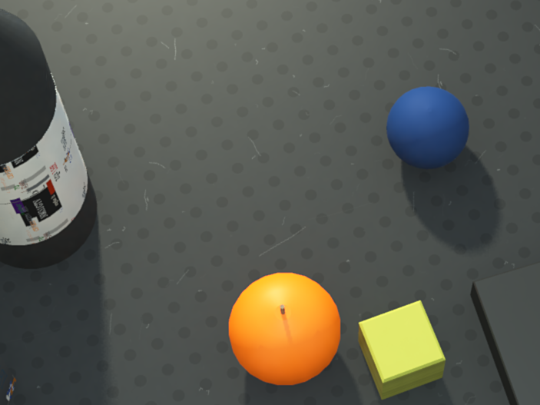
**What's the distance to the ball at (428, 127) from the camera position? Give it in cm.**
97.3 centimeters

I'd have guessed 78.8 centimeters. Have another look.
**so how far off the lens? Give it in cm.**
97.3 centimeters

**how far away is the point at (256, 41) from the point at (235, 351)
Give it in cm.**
21.9 centimeters

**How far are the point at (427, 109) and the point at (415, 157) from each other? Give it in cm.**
3 centimeters

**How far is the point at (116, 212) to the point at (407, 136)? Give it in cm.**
18.4 centimeters

